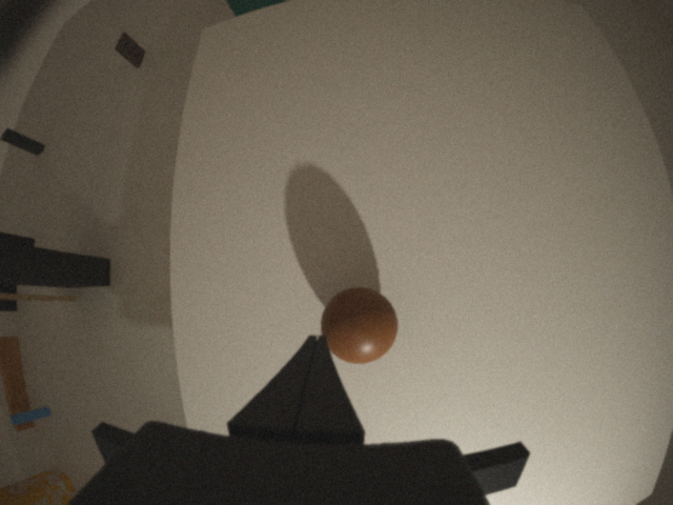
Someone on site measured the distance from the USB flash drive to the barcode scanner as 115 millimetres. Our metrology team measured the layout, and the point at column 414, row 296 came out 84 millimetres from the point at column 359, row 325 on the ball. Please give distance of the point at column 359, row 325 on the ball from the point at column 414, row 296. 84 millimetres
